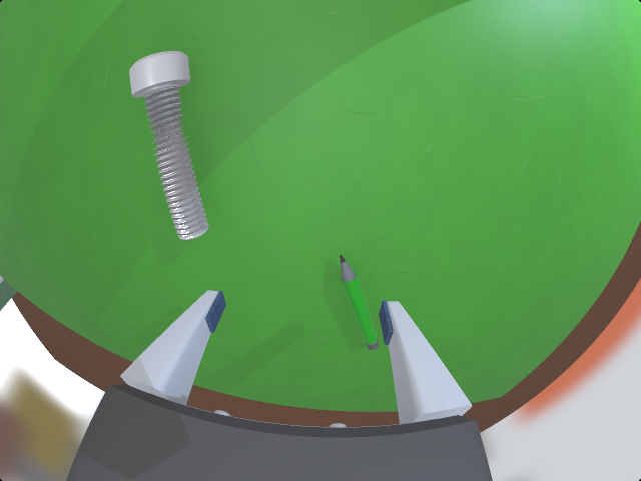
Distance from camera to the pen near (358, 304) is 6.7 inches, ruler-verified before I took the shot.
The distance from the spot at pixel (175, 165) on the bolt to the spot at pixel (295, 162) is 2.6 inches.
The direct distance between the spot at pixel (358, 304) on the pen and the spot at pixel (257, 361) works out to 5.4 inches.
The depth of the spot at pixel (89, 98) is 3.9 inches.
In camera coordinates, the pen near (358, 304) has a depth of 6.7 inches.
